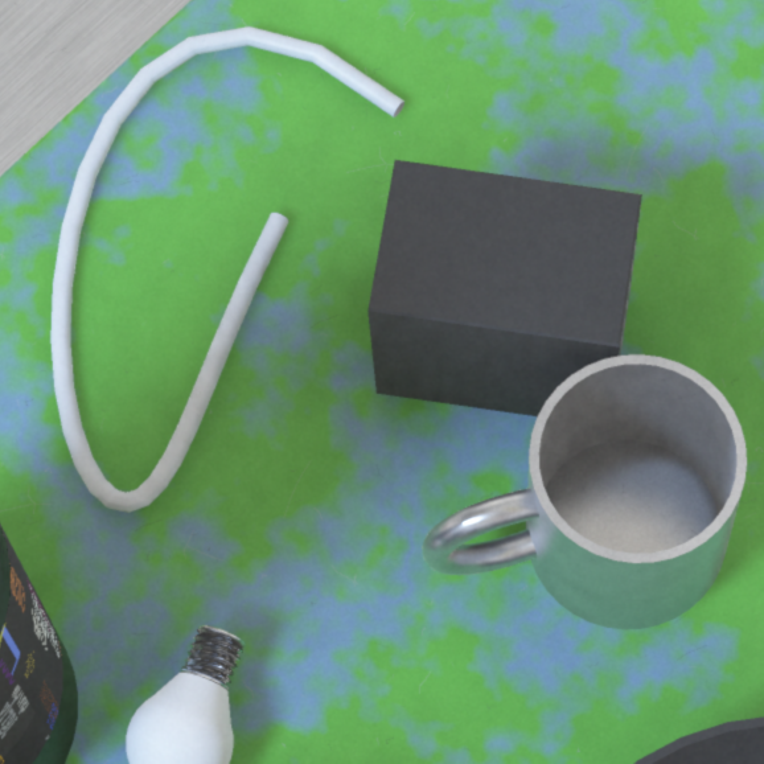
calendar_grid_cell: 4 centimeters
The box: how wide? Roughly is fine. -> I'd say 8 centimeters.
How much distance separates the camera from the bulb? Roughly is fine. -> Its depth is about 99 centimeters.
